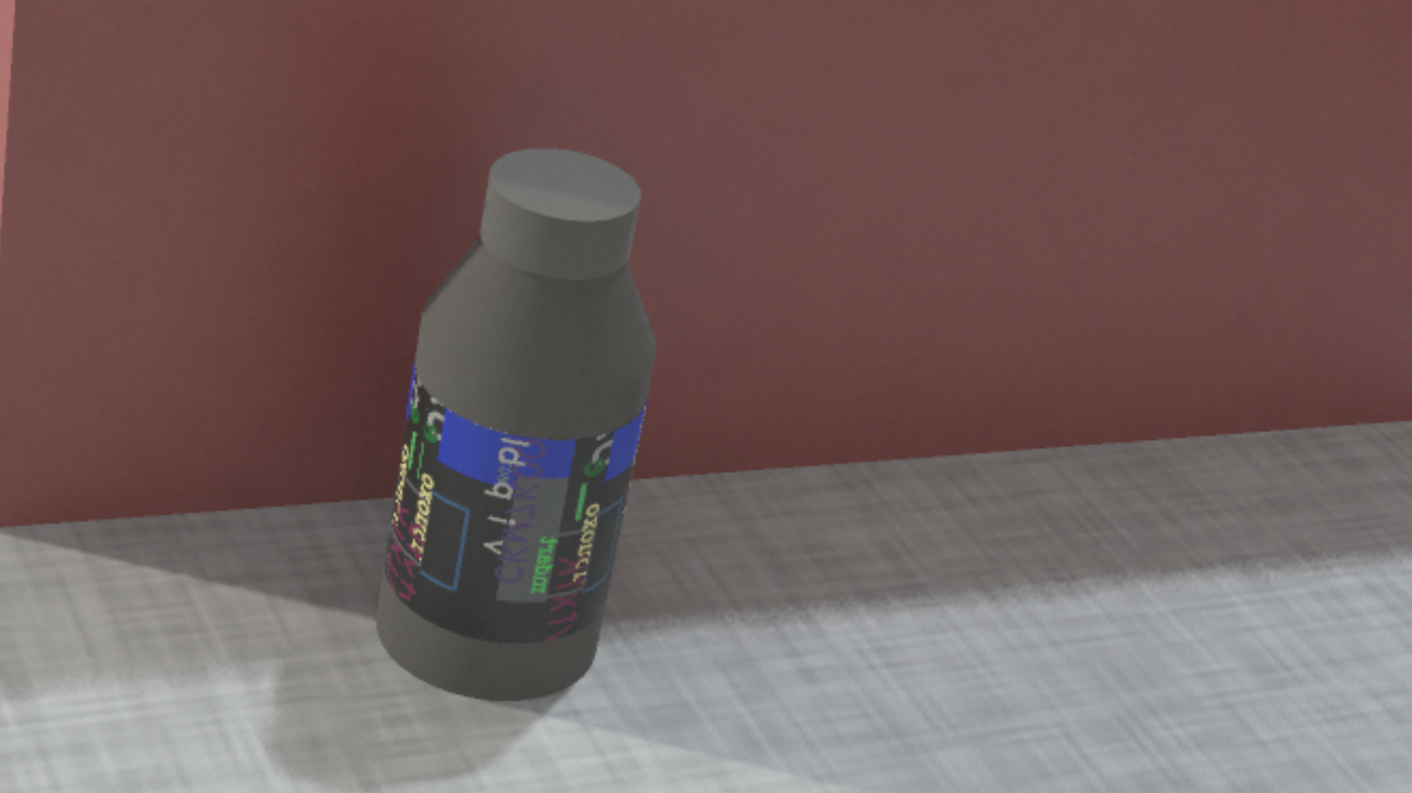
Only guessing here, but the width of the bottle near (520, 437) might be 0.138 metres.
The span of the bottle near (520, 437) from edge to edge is 0.046 metres.
